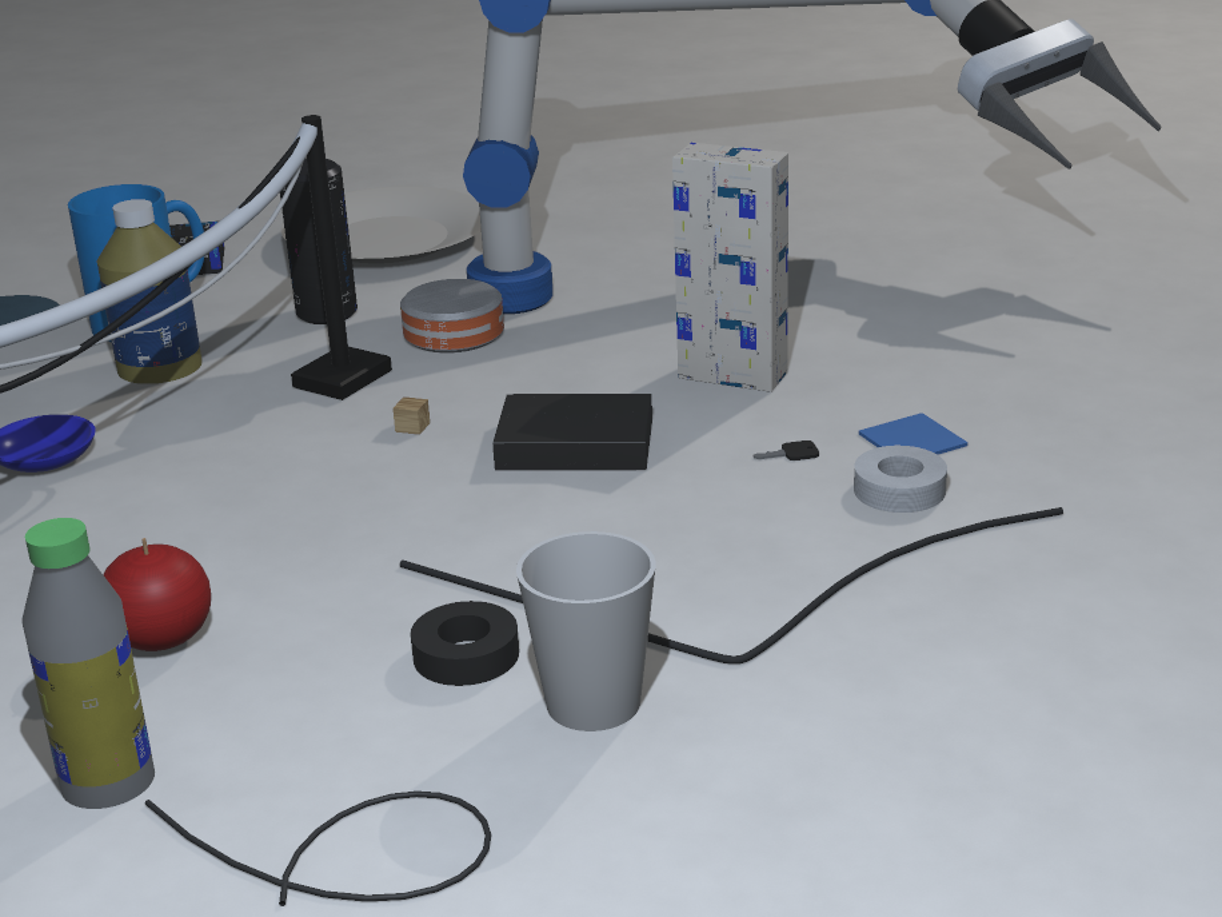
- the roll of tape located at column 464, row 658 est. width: 2.5 inches
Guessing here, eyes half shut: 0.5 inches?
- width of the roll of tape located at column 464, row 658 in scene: 2.5 inches
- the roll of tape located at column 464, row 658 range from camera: 42.2 inches
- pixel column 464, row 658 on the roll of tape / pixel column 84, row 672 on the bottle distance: 8.7 inches
